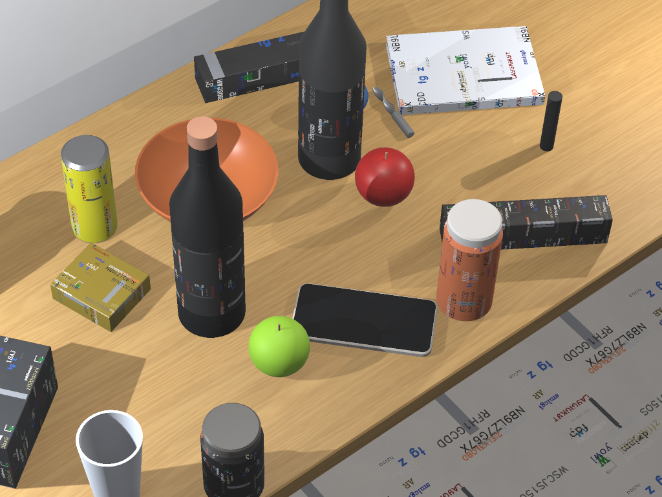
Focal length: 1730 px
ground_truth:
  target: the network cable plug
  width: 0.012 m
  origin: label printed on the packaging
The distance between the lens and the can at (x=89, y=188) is 1.9 m.
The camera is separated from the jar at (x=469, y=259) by 1.8 m.
